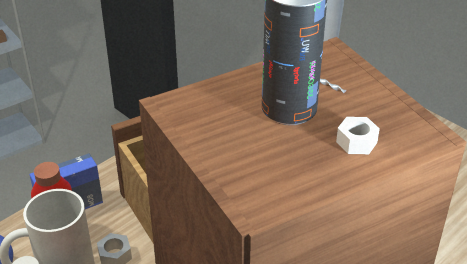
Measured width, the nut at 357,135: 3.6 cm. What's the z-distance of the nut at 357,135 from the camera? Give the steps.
Physical span = 3.6 cm (from the question)
Edges: (337, 135), (378, 135)
Span in pixels = 378 - 337 = 41 px
Focal length ≈ 740 px
Depth = focal length * physical span / span in pixels = 740 * 3.6 / 41 = 65.0 cm
